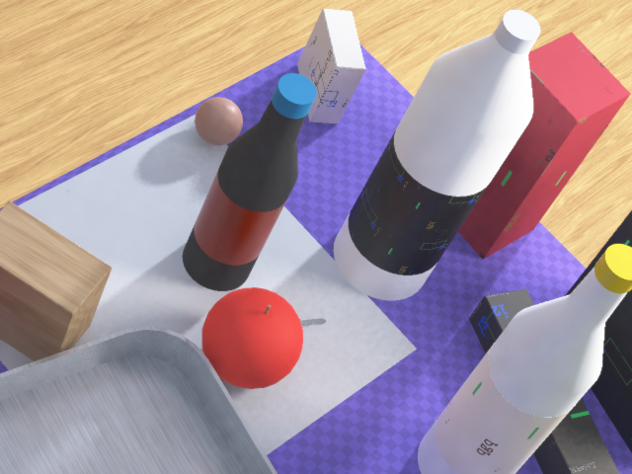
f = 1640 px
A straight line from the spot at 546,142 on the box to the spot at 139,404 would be 16 in long.
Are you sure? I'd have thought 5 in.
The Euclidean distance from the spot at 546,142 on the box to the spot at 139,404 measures 16 in.
